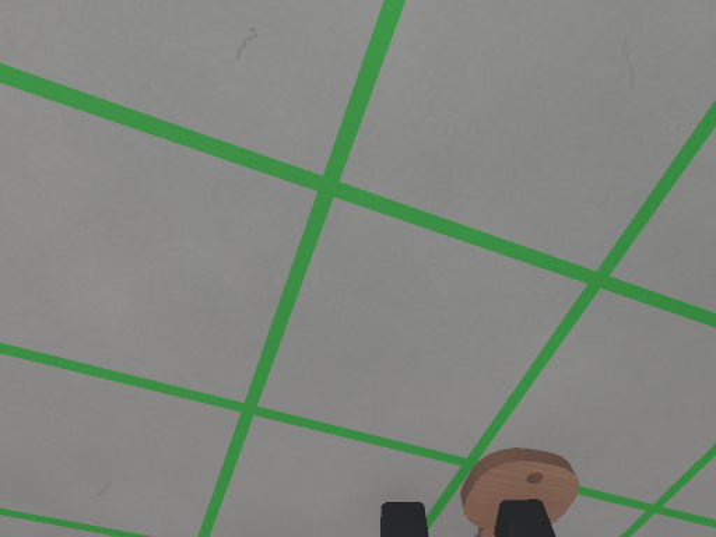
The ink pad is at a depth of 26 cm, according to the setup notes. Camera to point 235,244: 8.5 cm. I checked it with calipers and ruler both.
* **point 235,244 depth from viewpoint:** 8.5 cm
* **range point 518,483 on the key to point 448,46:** 9.7 cm
